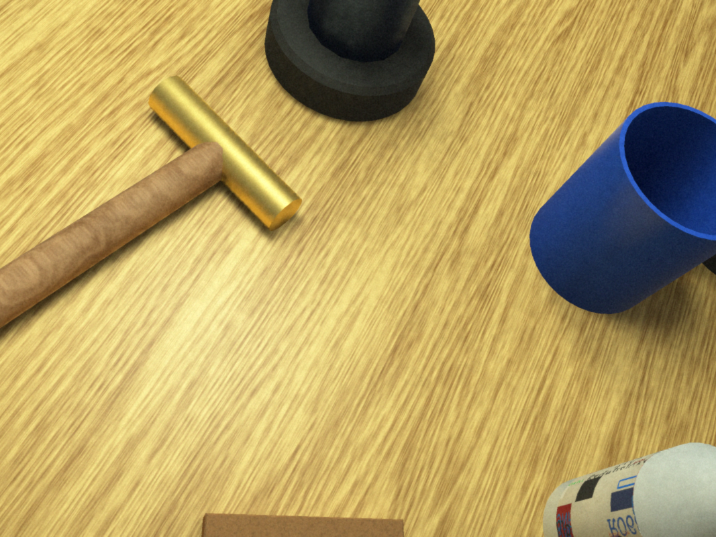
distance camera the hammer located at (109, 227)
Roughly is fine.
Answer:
~15 in
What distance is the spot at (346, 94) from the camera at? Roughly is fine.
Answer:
~18 in
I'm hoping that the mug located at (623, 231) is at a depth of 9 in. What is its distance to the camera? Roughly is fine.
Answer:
~16 in
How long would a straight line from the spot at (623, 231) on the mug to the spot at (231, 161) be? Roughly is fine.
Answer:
~9 in
